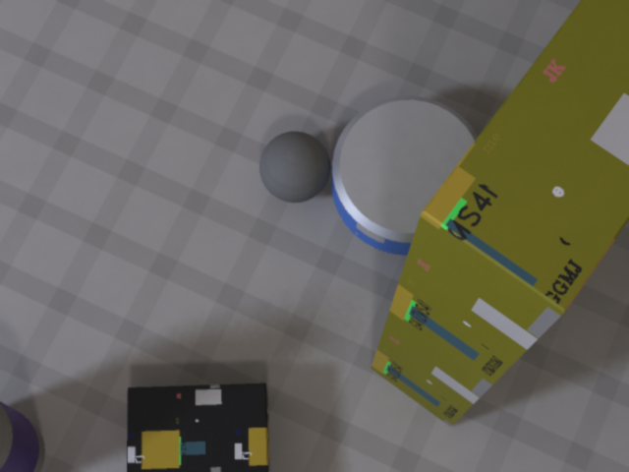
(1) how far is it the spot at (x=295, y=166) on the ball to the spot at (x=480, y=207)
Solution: 28.2 centimeters.
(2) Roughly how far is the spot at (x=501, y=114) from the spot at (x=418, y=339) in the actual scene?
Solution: 16.5 centimeters.
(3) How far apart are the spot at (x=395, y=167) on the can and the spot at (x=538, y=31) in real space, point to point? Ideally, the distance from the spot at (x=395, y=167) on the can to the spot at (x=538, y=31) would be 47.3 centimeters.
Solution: 13.7 centimeters.
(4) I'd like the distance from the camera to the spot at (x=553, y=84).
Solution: 38.4 centimeters.
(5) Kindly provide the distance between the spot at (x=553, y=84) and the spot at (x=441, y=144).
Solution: 27 centimeters.
